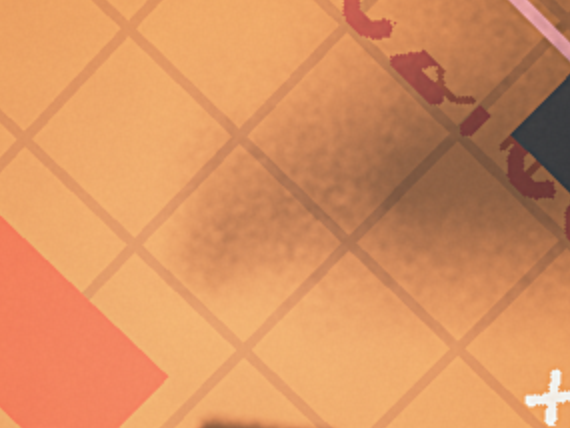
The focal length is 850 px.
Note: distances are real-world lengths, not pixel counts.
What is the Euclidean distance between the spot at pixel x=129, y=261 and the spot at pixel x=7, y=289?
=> 36 millimetres
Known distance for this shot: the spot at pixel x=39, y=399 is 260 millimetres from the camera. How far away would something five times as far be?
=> 1300 millimetres
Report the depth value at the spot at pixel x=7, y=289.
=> 257 millimetres
